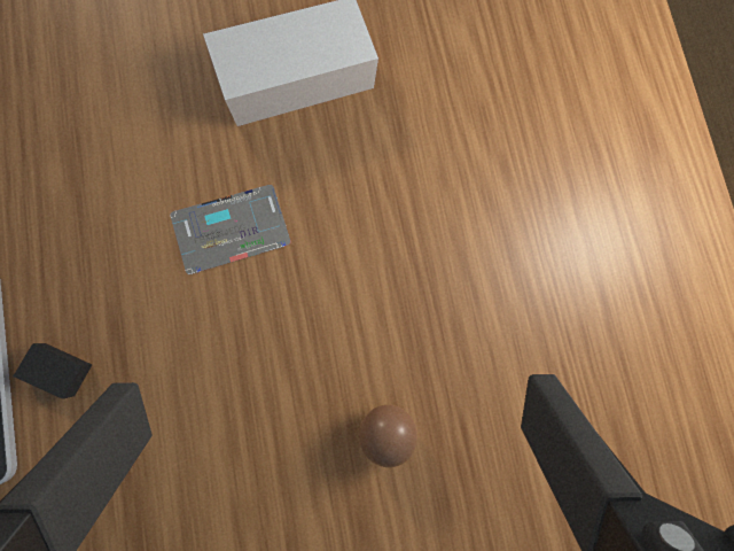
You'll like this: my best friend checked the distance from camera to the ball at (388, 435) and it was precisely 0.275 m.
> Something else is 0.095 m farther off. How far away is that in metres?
0.37
